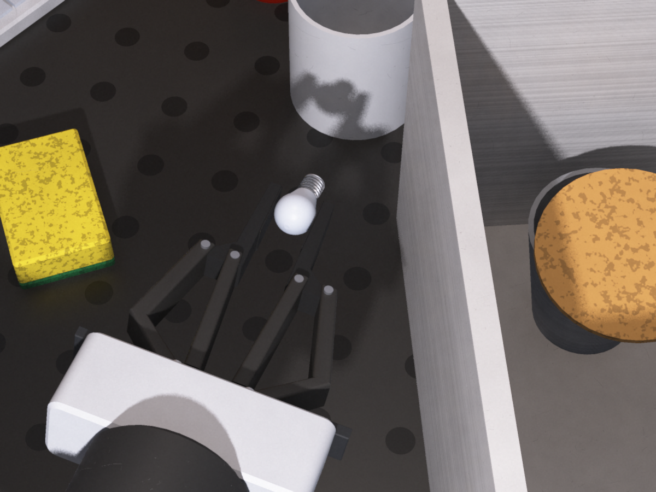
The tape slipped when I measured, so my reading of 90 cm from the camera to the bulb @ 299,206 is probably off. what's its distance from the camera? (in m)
0.712
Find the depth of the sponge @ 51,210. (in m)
0.869
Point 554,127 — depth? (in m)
0.816
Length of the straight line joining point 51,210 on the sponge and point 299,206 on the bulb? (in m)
0.219
